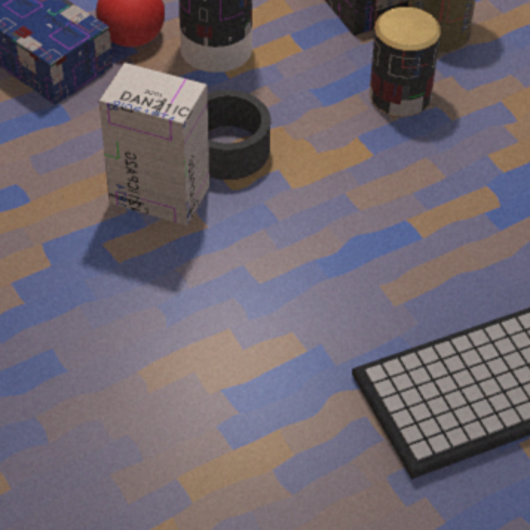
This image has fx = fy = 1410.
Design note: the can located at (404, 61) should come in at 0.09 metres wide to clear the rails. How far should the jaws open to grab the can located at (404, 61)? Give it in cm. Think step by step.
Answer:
Distance ≈ 160.1 cm
Edge pixels: (373, 58), (435, 64)
Size in pixels = √((435 − 373)² + (64 − 58)²) = 62 px
True size = distance × size in pixels ÷ focal length = 160.1 × 62 ÷ 1410 = 7.0 cm
